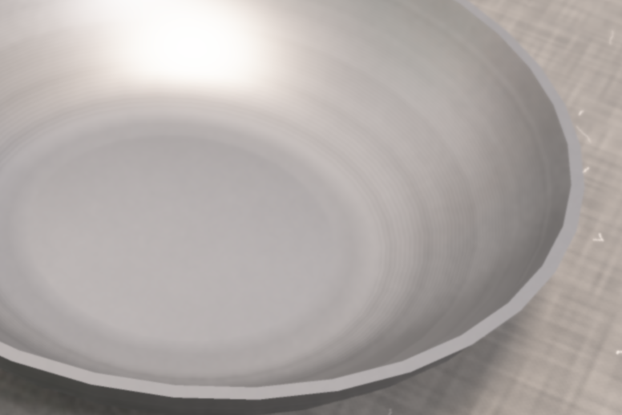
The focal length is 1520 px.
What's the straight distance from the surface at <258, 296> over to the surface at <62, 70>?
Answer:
8.9 cm
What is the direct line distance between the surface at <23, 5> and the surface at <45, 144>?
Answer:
3.9 cm
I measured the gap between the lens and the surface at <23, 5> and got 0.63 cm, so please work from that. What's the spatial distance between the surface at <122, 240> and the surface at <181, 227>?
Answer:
1.6 cm
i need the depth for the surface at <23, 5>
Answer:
I think there's been a mix-up: it looks like 39.8 cm, not 0.63 cm.
